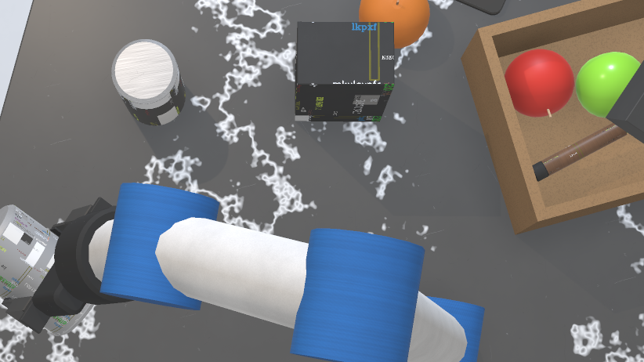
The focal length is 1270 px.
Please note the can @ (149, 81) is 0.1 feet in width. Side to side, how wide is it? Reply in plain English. According to the information above, 0.1 feet.
